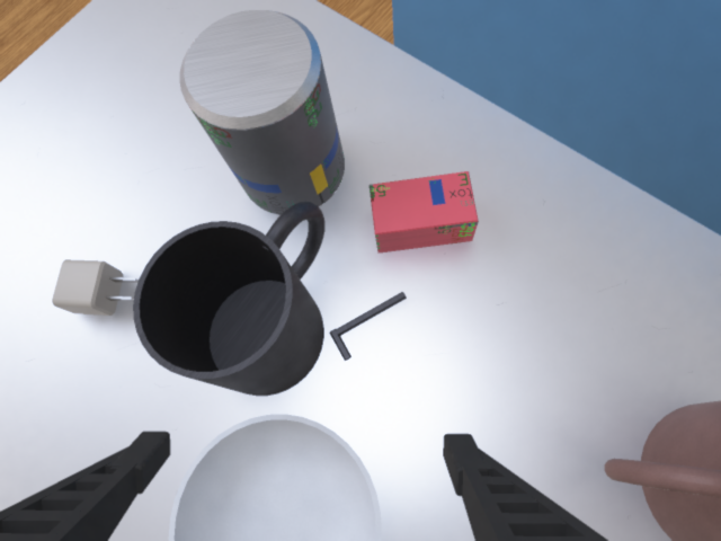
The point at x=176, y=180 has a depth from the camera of 36.7 cm.
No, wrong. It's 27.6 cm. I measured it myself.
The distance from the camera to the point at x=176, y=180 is 27.6 cm.
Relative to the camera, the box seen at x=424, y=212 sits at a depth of 23 cm.
